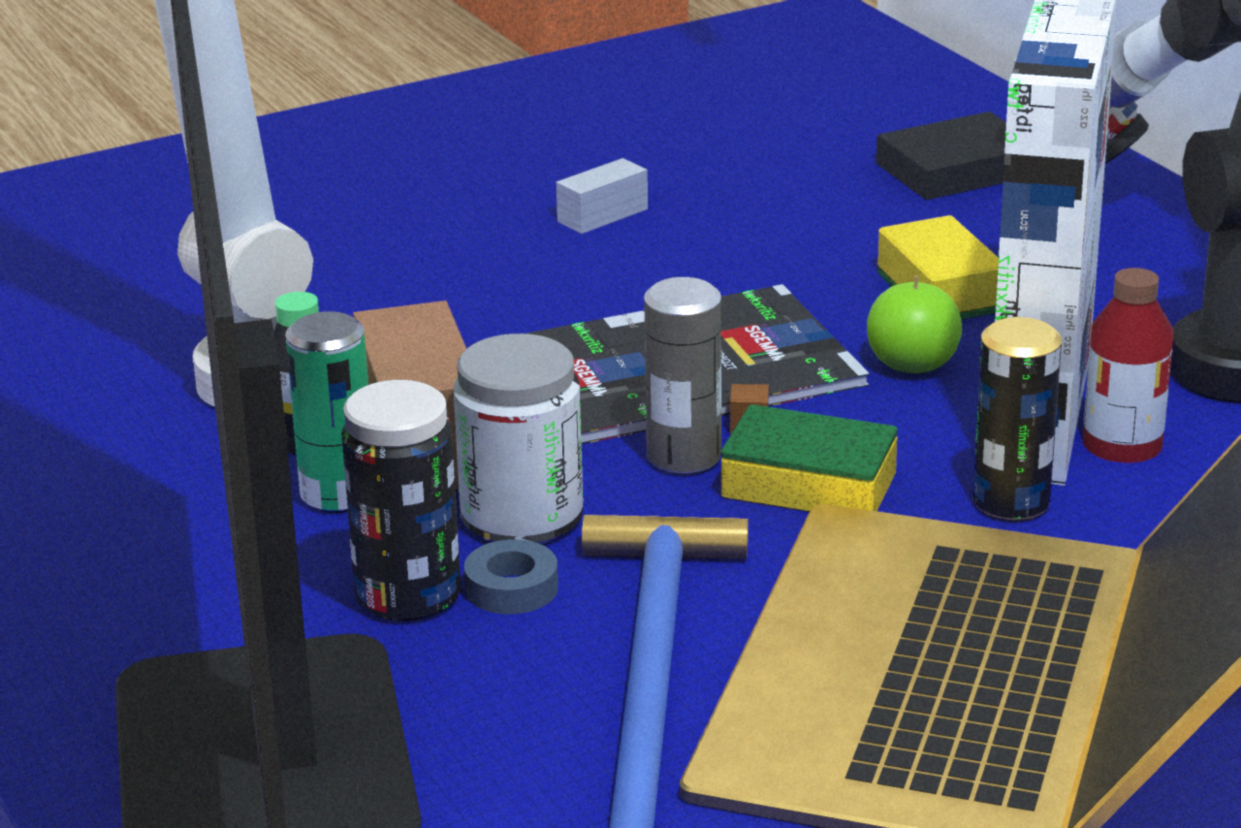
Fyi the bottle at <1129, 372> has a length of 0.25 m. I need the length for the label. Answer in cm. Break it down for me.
Real size = 25.0 cm, as given
There's nothing to calculate: the length is 25.0 cm.
